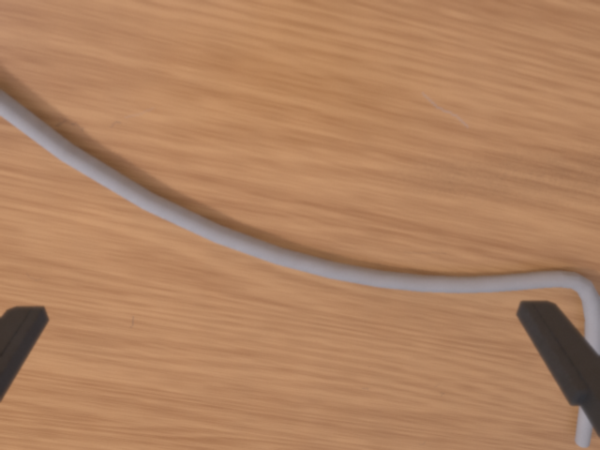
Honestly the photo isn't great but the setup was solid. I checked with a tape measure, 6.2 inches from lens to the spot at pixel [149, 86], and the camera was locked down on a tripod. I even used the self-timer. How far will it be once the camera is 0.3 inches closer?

5.9 inches

